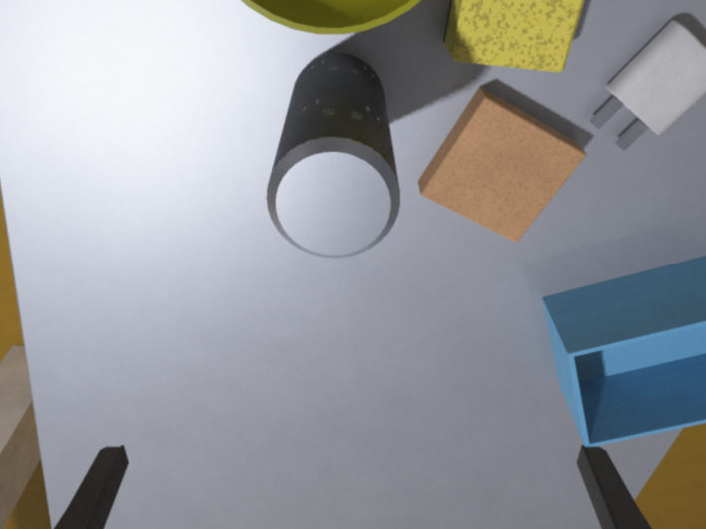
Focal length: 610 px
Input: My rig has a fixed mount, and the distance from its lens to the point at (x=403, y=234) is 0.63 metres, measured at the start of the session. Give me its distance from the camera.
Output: 0.63 metres
